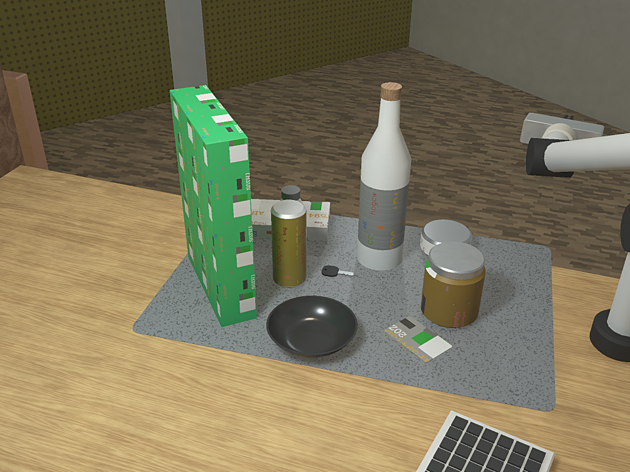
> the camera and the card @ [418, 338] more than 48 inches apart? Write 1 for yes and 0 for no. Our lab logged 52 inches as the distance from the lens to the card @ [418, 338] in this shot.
1
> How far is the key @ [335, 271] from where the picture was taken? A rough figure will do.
about 59 inches
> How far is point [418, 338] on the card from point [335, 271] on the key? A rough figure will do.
about 10 inches
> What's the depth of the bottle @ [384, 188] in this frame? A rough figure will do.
about 55 inches
